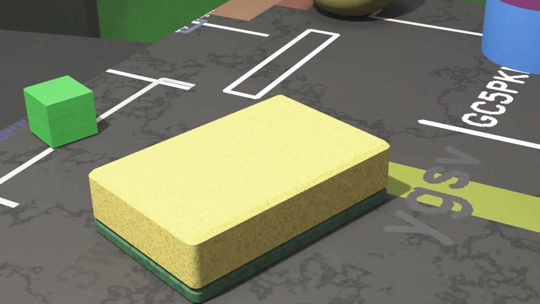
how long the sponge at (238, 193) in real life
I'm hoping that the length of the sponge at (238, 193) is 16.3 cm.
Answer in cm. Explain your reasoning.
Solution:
Depth ≈ 37.5 cm
Edge pixels: (119, 247), (384, 140)
Span in pixels = sqrt((384 - 119)^2 + (247 - 140)^2) = 286 px
Focal length ≈ 850 px
Real span = depth * span in pixels / focal length = 37.5 * 286 / 850 = 12.6 cm
